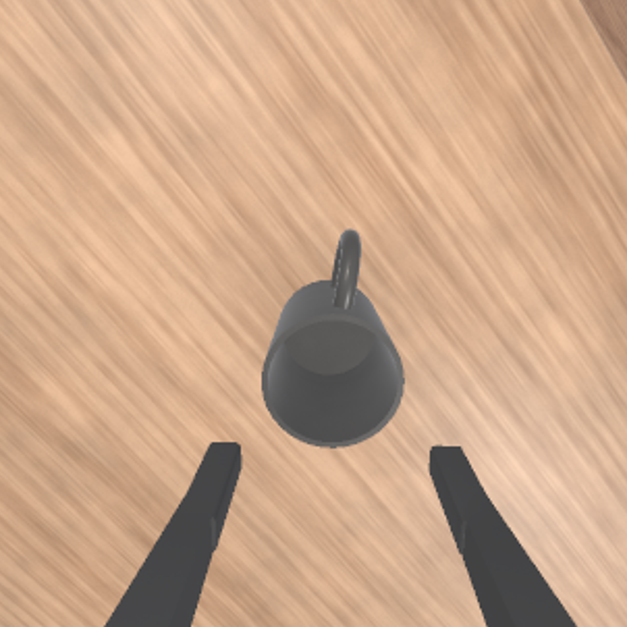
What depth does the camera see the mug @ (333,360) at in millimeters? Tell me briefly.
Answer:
Maybe 299 mm.
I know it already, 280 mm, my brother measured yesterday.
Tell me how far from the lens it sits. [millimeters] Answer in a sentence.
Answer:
It's 280 mm, as stated.
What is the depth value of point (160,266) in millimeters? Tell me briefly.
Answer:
Depth: 271 mm.
